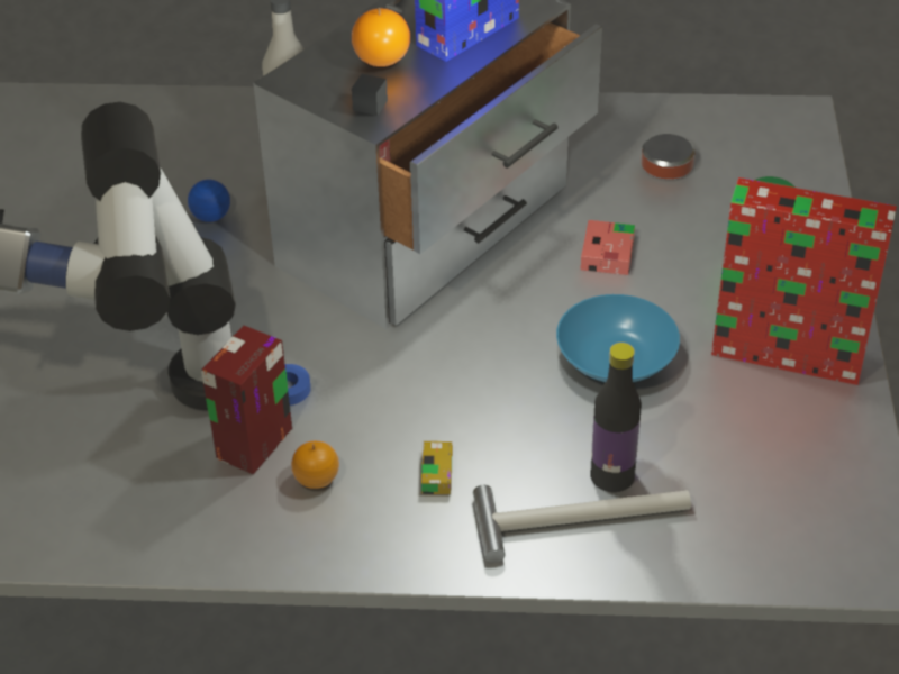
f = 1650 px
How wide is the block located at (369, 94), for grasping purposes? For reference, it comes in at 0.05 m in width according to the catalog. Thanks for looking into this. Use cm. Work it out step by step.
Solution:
Physical span = 5.0 cm (given)
No estimate is needed, so the answer is 5.0 cm.
